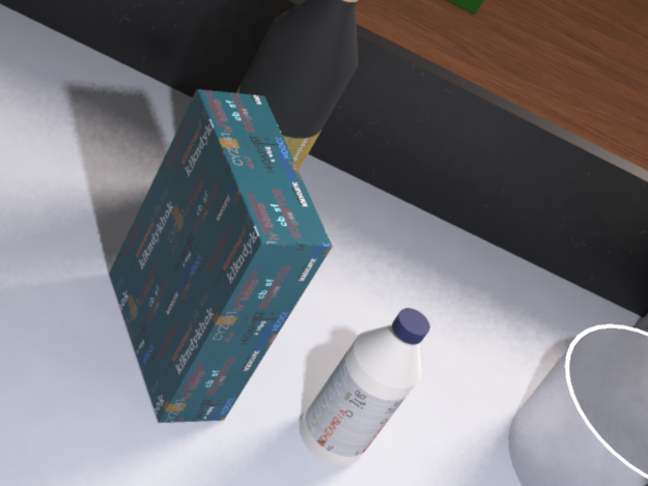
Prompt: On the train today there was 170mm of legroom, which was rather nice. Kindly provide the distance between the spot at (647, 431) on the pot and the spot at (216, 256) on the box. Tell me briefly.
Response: That's roughly 574mm.

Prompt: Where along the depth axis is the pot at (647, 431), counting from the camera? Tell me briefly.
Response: Somewhere near 1483mm.

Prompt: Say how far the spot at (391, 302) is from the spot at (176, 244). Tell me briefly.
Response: They're about 337mm apart.

